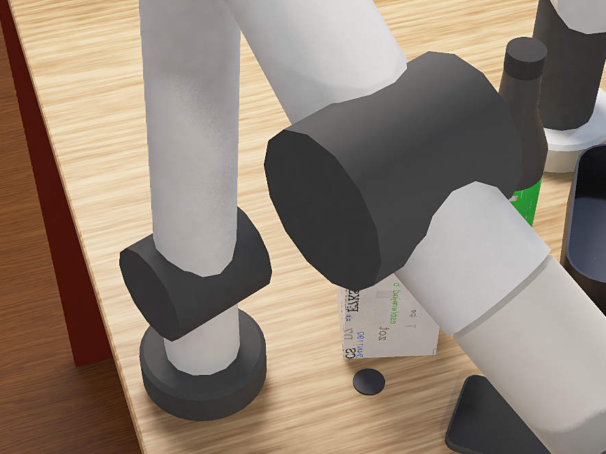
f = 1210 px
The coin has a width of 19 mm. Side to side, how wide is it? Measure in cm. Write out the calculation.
Real span: about 1.9 cm, as given
So the width is 1.9 cm.
